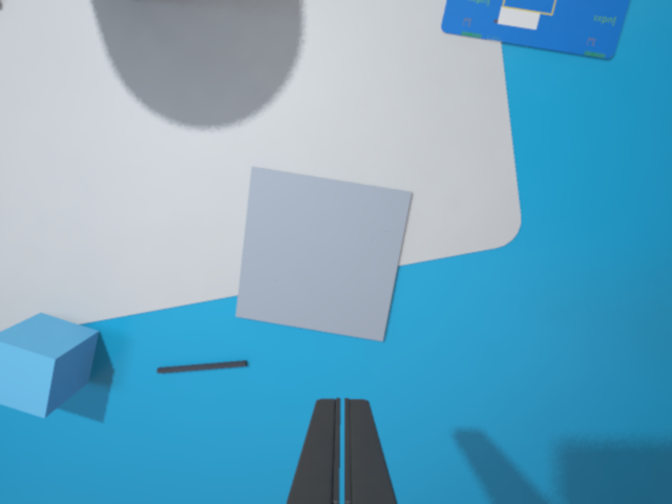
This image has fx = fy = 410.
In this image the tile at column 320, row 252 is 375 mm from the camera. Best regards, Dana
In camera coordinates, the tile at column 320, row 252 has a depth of 375 mm.
